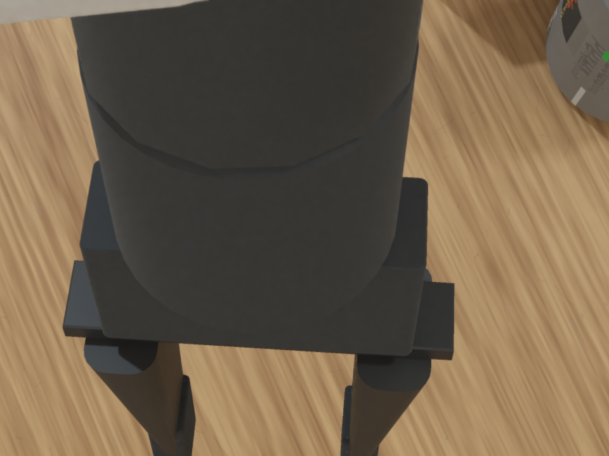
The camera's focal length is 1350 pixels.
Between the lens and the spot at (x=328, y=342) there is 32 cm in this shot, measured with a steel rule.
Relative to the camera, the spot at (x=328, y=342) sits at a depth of 32 cm.
